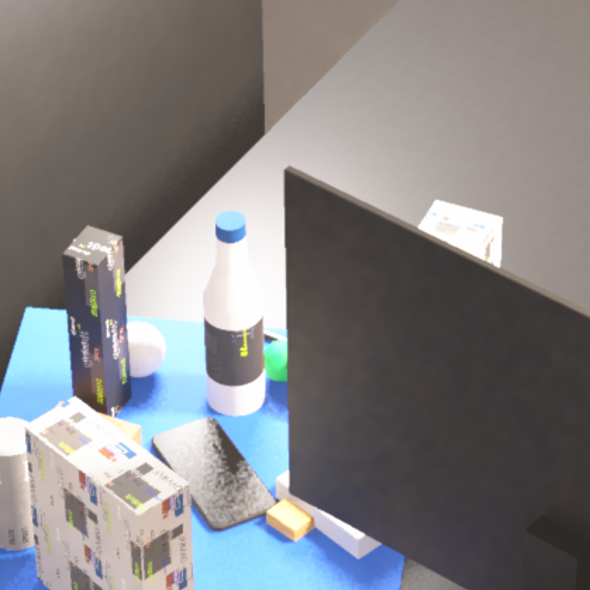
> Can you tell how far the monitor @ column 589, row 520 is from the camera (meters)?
Around 2.8 m
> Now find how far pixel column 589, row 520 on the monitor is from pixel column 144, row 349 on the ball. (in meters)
Around 0.7 m
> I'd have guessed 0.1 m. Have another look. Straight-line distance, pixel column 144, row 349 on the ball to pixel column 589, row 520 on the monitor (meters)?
Around 0.7 m
